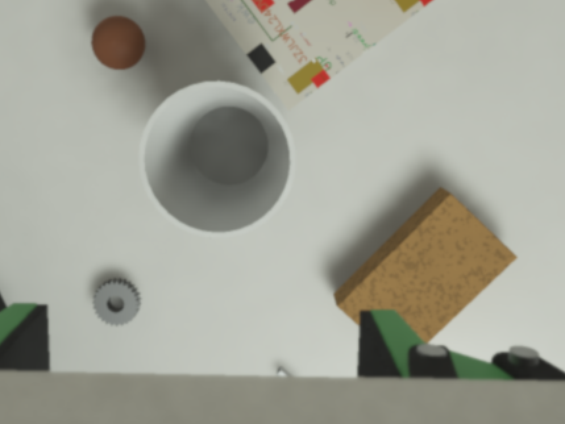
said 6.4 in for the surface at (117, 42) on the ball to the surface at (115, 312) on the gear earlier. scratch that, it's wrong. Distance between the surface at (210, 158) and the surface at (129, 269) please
approx 3.8 in
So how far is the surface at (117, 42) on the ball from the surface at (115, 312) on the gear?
About 7.2 in.
